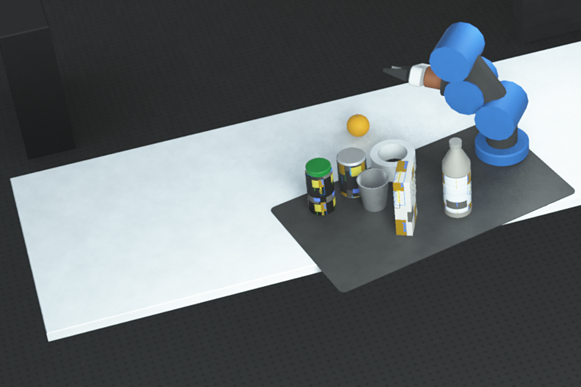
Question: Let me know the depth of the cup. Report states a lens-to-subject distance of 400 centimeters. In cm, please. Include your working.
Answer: Distance ~ 400.0 cm (given)
So the depth is 400.0 cm.
